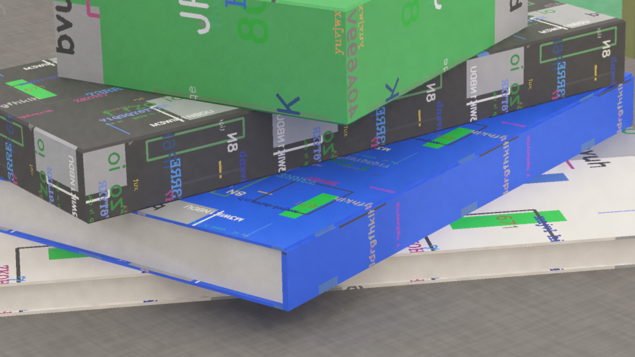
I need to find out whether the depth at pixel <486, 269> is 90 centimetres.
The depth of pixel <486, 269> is 67 centimetres.
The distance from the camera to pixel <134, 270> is 65 centimetres.
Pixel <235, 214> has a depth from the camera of 64 centimetres.
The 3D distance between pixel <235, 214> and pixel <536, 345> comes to 10 centimetres.
